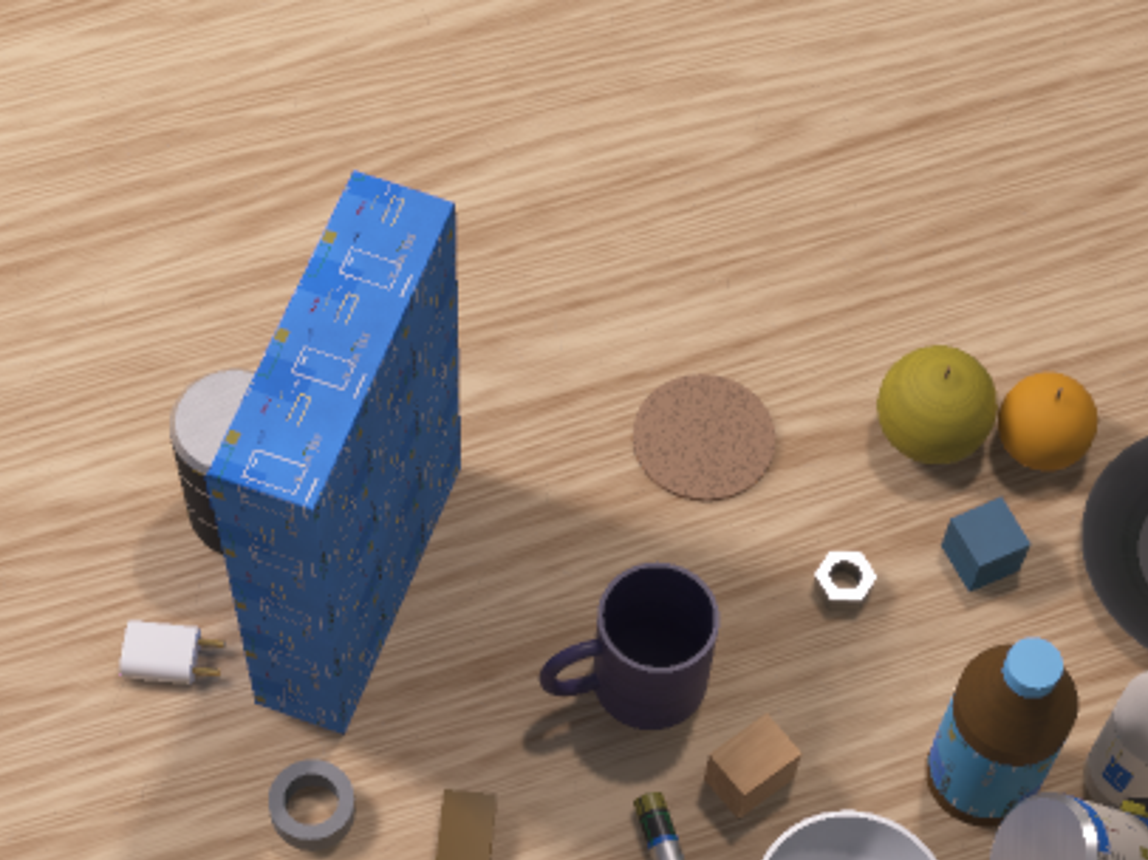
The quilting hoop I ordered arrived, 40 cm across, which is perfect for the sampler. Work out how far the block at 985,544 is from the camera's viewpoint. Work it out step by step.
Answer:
True size ~ 4.6 cm
Endpoints: (950, 562), (1018, 527)
Size in the image = sqrt((1018 - 950)**2 + (562 - 527)**2) = 76 px
Focal length ~ 2500 px
Depth = focal length * true size / size in the image = 2500 * 4.6 / 76 = 151.3 cm
